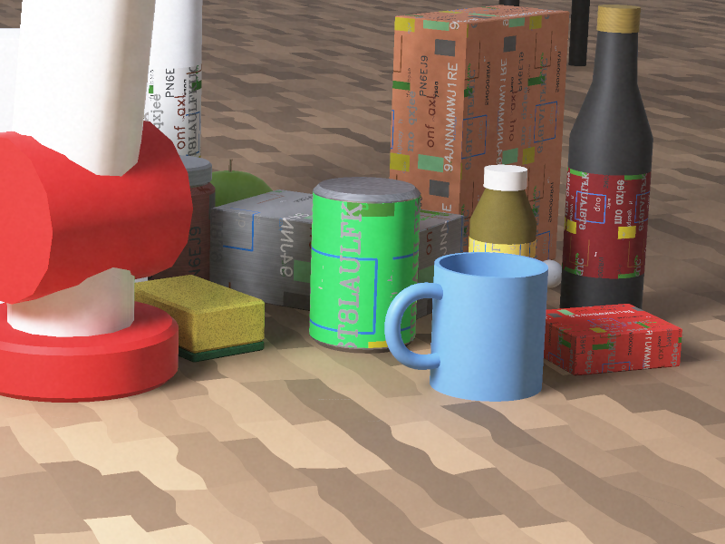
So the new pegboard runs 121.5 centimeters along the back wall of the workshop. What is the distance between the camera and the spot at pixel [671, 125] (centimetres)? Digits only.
234.2

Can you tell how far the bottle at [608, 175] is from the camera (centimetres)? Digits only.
132.6

